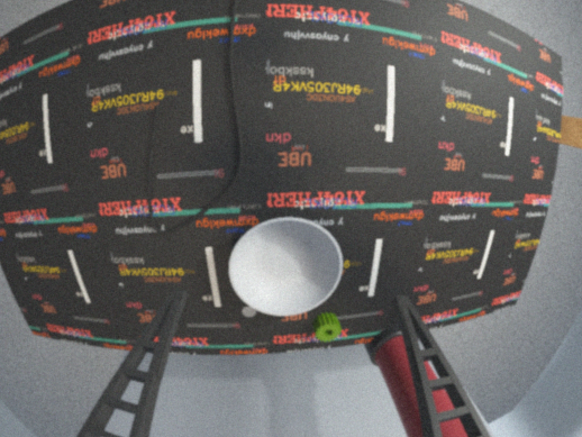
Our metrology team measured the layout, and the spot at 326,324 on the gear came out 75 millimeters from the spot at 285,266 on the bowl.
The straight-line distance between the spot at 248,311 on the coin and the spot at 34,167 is 273 millimeters.
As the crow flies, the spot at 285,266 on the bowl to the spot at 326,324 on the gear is 75 millimeters.
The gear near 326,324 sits 261 millimeters from the camera.
